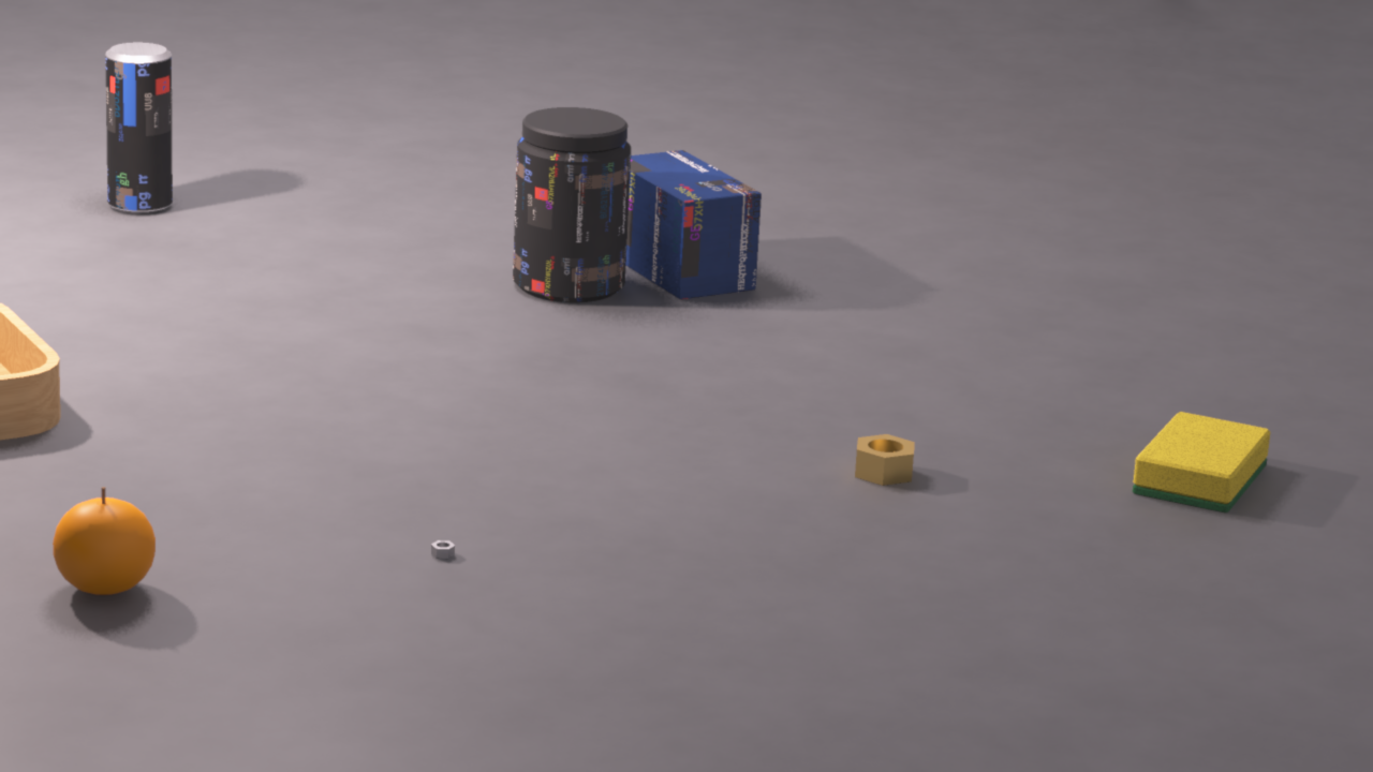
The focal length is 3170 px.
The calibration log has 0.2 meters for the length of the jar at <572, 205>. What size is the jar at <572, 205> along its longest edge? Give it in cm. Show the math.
True span ≈ 20.0 cm (as stated)
Answer: 20.0 cm
